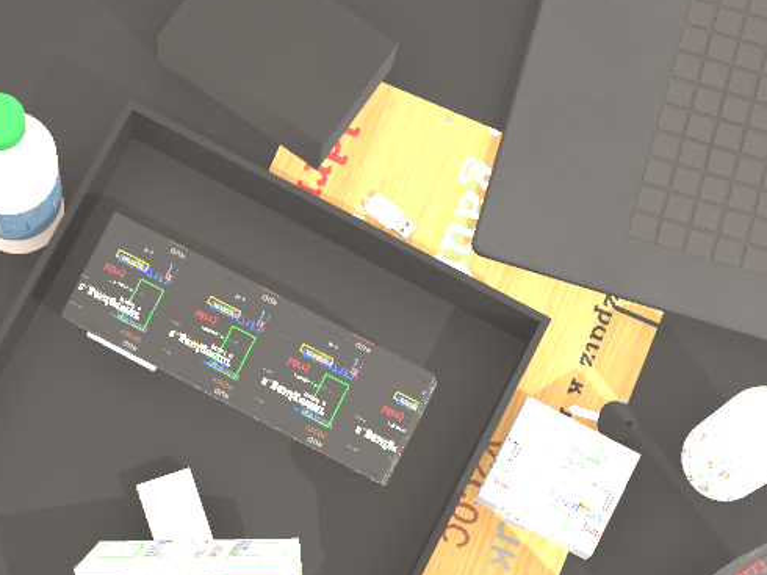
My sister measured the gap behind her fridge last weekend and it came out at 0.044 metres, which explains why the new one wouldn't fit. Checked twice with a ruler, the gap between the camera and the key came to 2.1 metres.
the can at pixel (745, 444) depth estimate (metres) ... 1.9
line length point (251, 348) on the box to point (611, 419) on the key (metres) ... 0.3
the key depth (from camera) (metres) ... 2.1
